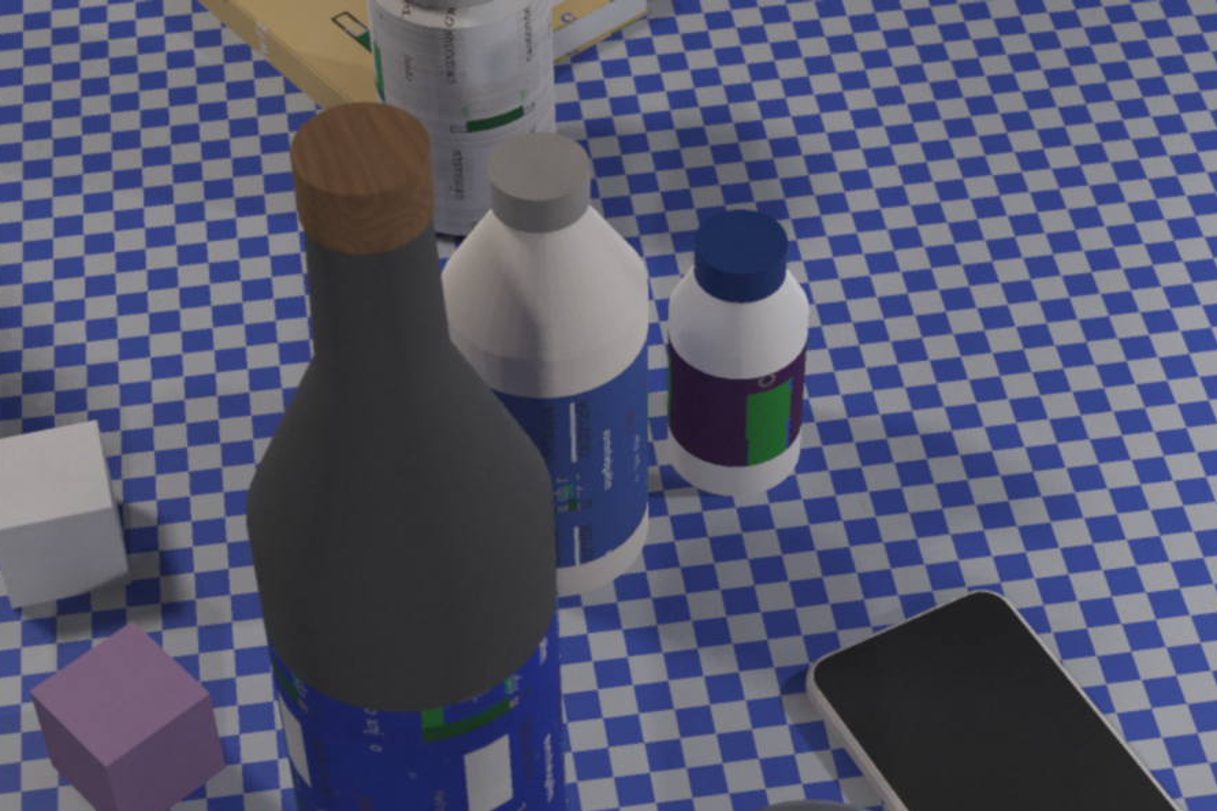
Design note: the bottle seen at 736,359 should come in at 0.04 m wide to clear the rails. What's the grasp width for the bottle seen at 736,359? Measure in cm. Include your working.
Depth ≈ 84.4 cm
Endpoints: (669, 351), (806, 354)
Size in the image = √((806 − 669)² + (354 − 351)²) = 137 px
Focal length ≈ 2580 px
True size = depth × size in the image / focal length = 84.4 × 137 / 2580 = 4.5 cm
